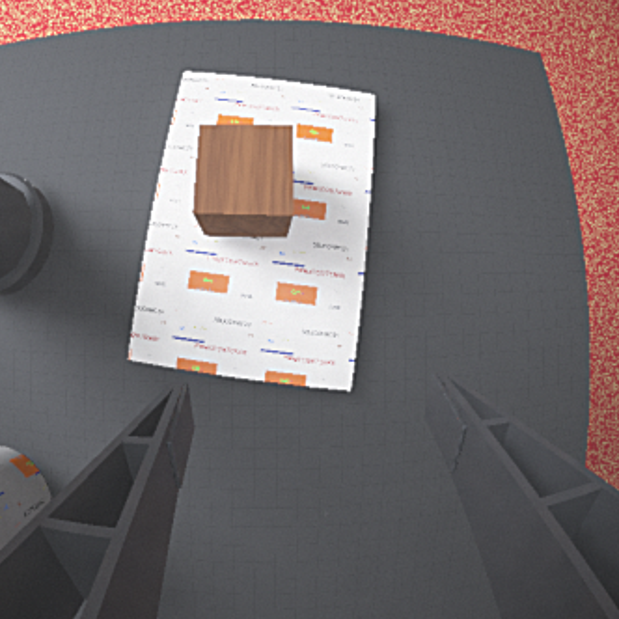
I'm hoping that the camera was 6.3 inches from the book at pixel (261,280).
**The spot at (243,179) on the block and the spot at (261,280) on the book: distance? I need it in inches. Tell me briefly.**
Straight line: 2.8 inches.

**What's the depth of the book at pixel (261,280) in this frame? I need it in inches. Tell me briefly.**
I'd estimate 10.7 inches.

